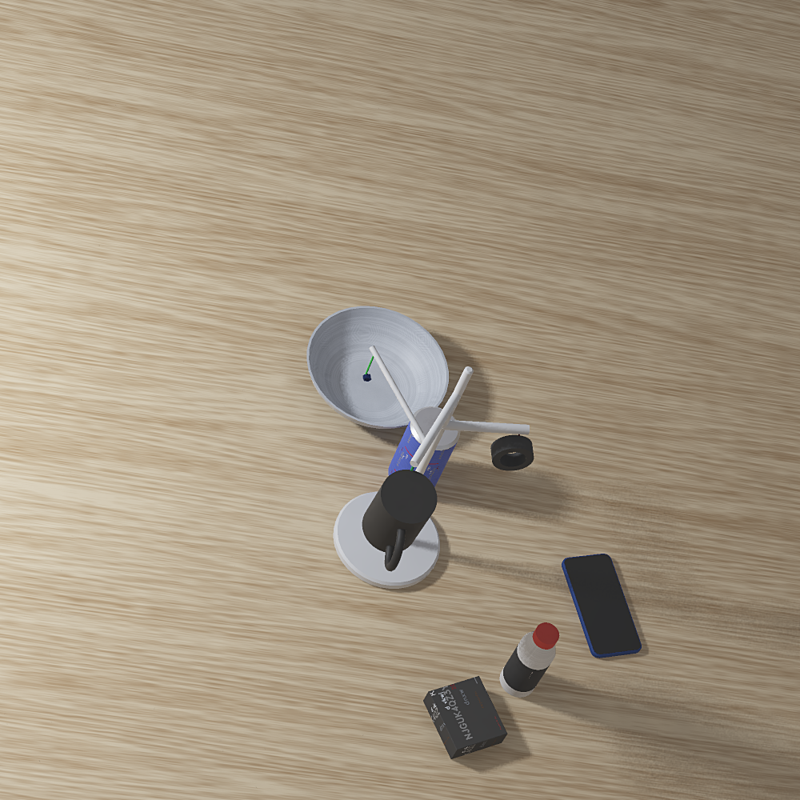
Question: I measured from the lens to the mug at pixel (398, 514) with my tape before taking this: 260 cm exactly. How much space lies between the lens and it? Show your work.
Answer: Depth ≈ 260.0 cm (as stated)
There's nothing to calculate: the depth is 260.0 cm.
